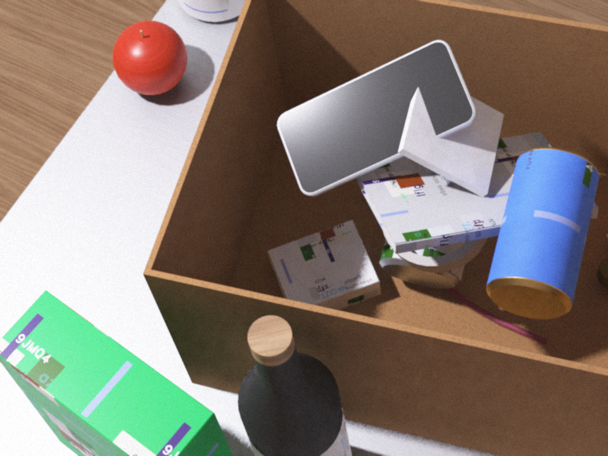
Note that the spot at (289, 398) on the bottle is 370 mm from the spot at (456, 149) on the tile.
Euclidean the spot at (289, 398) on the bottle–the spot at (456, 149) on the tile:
370 mm
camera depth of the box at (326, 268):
1680 mm
